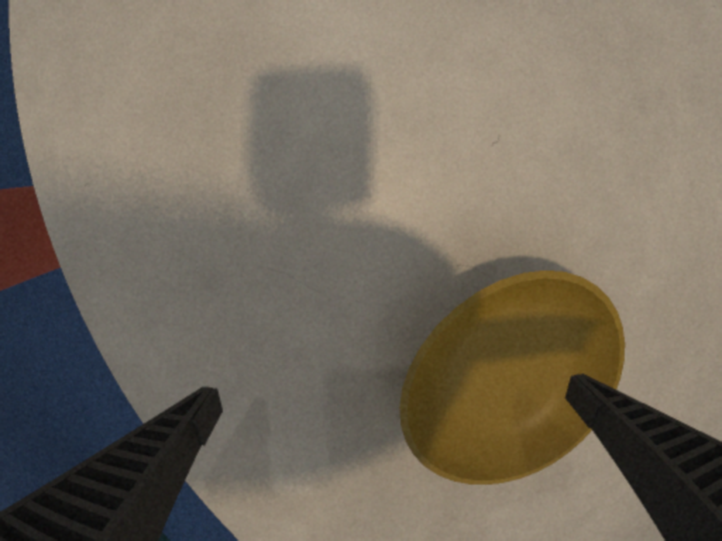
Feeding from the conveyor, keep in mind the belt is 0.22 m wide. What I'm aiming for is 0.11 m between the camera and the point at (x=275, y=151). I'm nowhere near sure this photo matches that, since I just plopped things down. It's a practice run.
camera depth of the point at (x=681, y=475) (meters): 0.045
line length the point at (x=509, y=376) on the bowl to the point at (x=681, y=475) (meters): 0.104
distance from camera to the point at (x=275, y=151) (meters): 0.128
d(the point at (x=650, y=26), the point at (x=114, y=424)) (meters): 1.585
